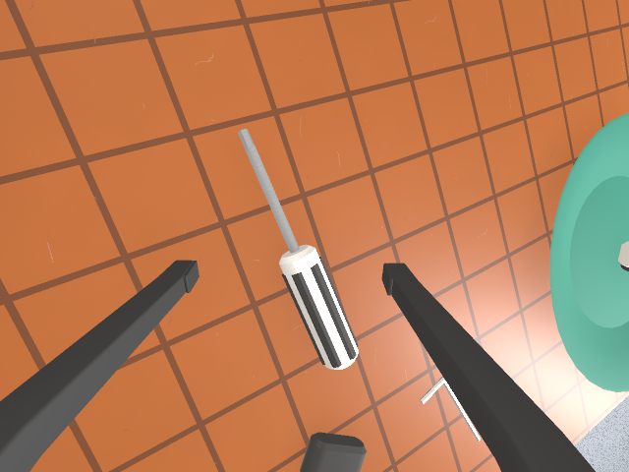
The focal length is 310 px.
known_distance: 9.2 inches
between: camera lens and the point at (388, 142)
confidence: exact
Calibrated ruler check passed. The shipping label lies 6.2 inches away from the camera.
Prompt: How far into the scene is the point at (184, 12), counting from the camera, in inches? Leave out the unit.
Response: 7.1

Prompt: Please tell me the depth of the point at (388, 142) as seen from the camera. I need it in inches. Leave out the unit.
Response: 9.2

